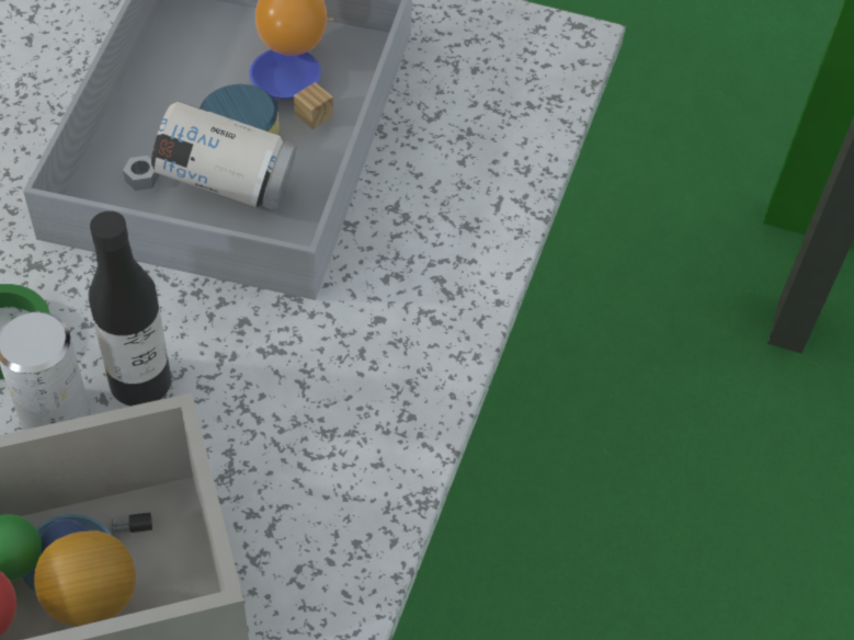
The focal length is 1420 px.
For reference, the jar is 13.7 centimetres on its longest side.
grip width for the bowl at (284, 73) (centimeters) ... 7.8
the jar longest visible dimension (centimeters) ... 13.7
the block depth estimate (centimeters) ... 153.1
